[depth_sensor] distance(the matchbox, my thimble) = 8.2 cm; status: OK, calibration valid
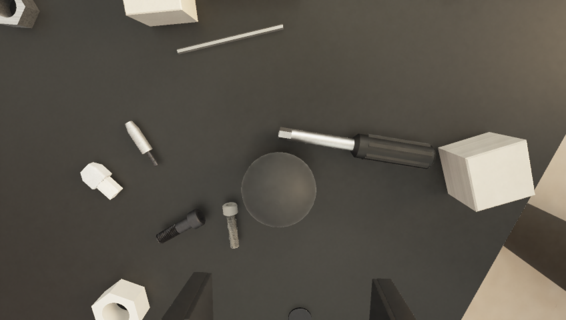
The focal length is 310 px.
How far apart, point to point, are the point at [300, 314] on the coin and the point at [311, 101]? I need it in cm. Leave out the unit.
19.7
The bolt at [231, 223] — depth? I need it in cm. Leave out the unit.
26.1
